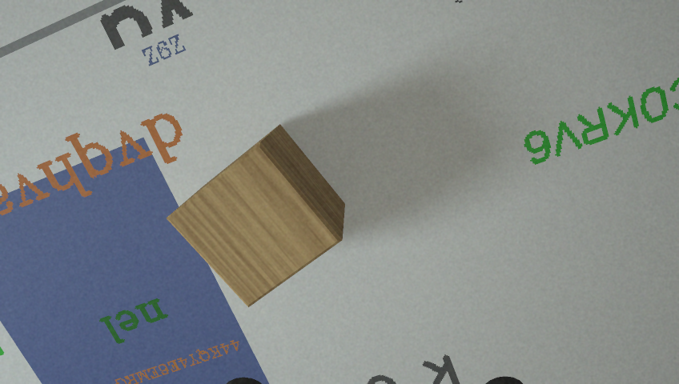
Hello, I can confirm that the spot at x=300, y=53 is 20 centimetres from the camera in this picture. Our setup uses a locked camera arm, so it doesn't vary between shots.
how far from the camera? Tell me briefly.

20 centimetres, going by the figure you gave.

